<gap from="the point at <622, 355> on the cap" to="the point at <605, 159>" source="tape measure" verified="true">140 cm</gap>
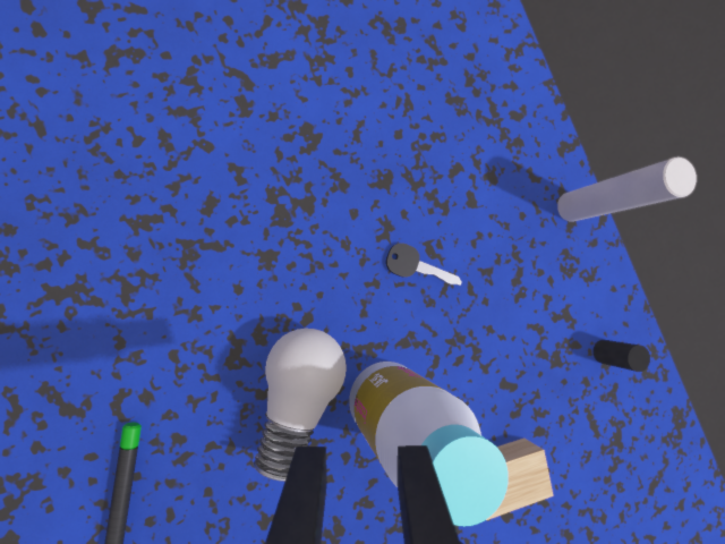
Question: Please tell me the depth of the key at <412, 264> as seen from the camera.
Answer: About 31.4 cm.

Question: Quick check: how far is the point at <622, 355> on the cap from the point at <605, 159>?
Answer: 140 cm.

